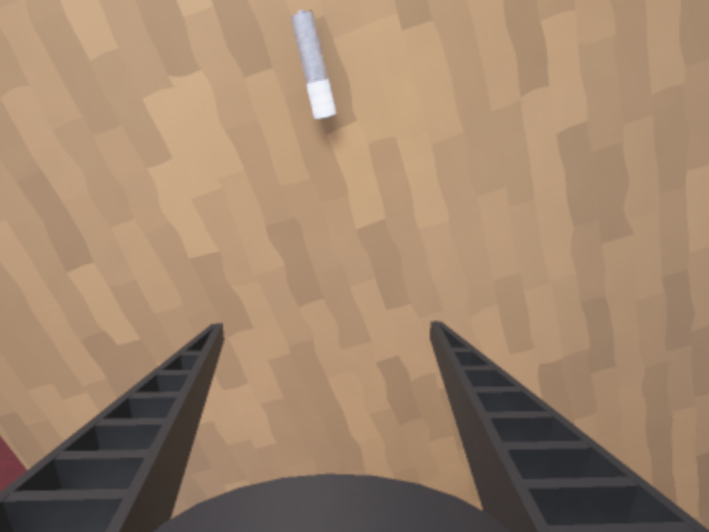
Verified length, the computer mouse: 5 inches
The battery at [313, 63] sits 8.7 inches from the camera.
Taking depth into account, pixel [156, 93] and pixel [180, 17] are 1.4 inches apart.
